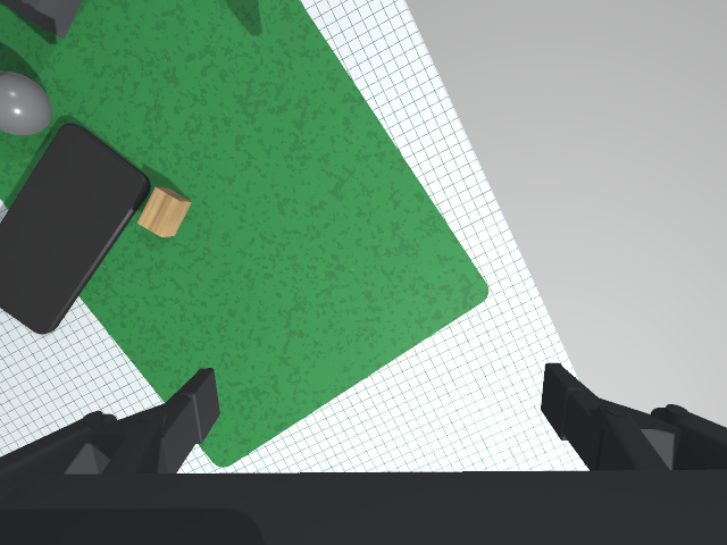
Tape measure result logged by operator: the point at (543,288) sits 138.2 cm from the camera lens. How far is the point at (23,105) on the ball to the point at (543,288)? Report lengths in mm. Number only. 1395
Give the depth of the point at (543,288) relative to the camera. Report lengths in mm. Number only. 1382
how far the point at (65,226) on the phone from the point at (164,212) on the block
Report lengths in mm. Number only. 113
